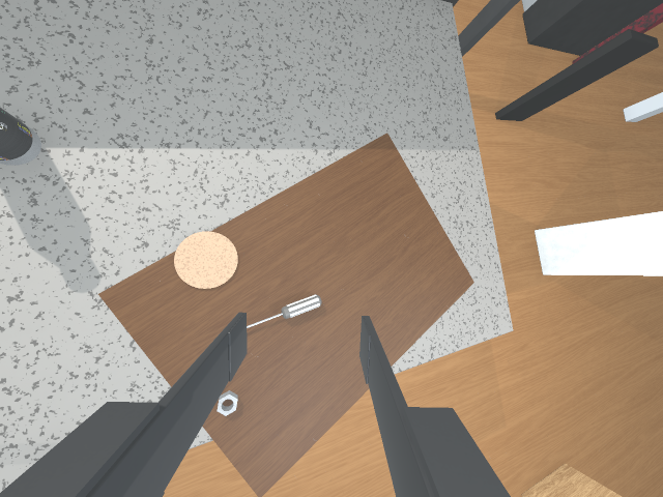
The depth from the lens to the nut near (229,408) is 0.368 metres.
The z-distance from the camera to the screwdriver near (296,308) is 0.401 metres.
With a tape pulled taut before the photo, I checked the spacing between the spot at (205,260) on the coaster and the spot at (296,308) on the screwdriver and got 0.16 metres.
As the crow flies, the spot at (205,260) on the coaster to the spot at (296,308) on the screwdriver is 0.16 metres.
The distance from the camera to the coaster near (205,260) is 0.386 metres.
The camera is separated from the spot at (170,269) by 0.373 metres.
